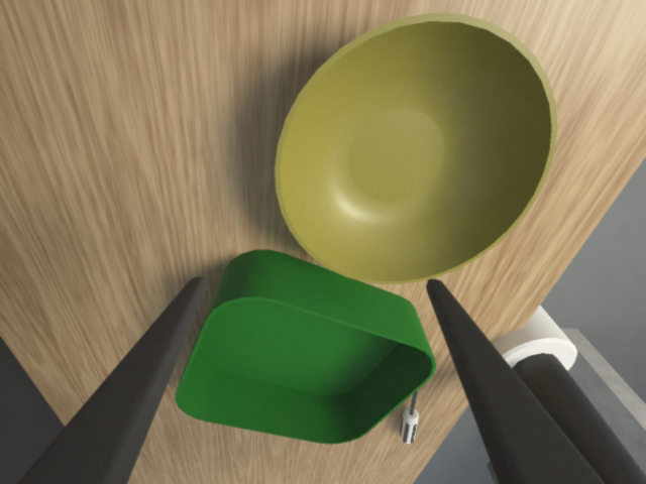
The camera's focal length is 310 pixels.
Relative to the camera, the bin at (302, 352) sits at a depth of 33.6 cm.
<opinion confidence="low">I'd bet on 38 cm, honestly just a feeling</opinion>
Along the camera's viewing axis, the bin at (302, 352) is 33.6 cm out.
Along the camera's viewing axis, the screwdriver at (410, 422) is 39.9 cm out.
